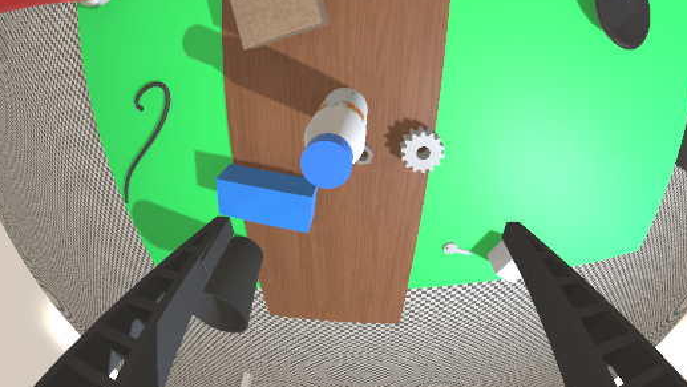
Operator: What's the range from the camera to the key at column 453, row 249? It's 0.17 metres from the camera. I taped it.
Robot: 0.17 metres.
